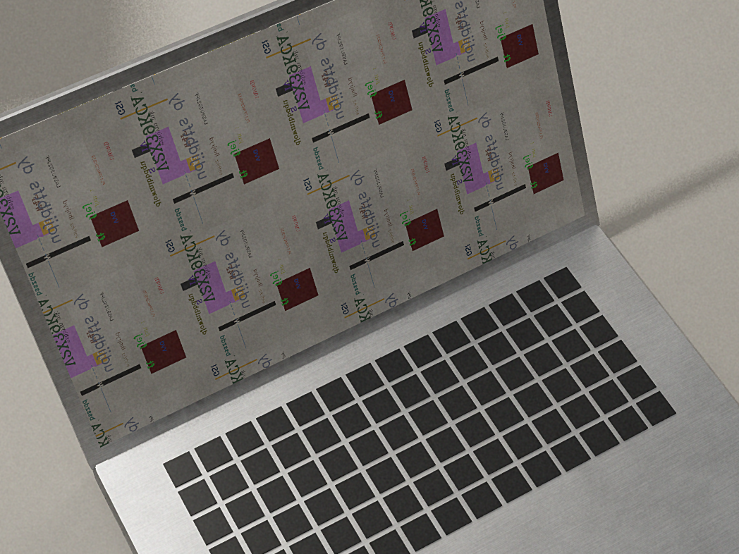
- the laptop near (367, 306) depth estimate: 85.5 centimeters.
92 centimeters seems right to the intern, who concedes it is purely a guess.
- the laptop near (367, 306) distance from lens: 85.5 centimeters.
